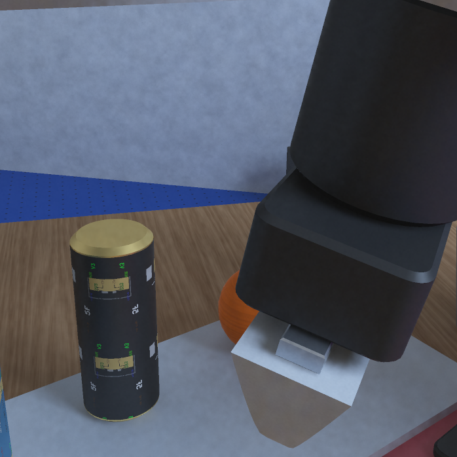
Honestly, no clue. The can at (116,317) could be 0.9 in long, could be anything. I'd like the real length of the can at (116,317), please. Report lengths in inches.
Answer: Looks like 5.5 in.
